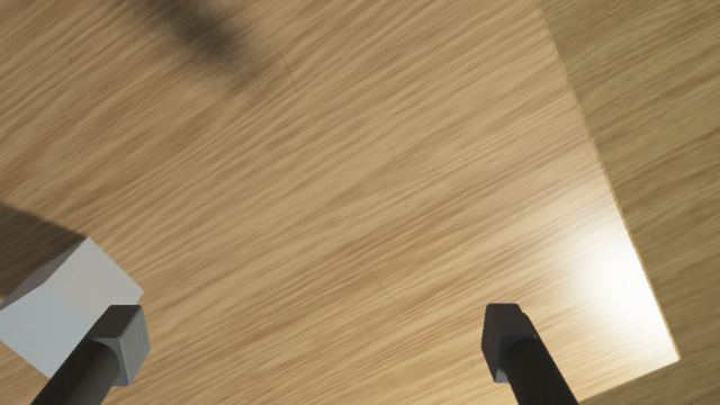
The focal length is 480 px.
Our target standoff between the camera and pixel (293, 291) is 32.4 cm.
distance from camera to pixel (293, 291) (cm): 23.2
